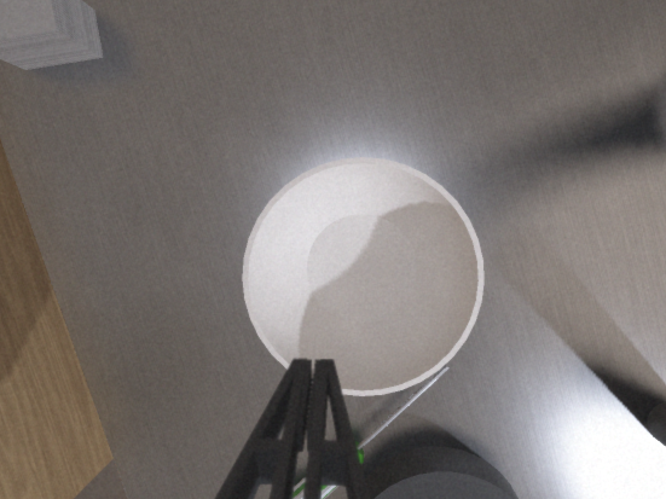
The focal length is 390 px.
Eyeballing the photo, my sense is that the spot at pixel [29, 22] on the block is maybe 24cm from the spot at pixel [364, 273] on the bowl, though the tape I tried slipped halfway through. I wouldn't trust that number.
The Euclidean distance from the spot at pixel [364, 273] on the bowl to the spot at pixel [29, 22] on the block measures 22cm.
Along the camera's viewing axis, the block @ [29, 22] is 20cm out.
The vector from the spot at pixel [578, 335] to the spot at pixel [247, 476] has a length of 22.8cm.
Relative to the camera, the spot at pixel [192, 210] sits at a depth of 24.2cm.
